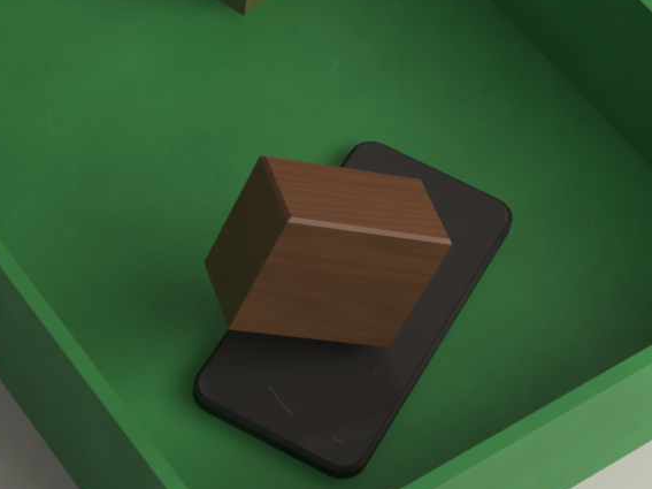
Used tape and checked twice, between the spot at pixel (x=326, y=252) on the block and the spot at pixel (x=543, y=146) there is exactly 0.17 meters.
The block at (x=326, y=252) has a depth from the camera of 0.79 meters.
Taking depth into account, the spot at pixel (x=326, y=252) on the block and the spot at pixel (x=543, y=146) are 0.17 meters apart.
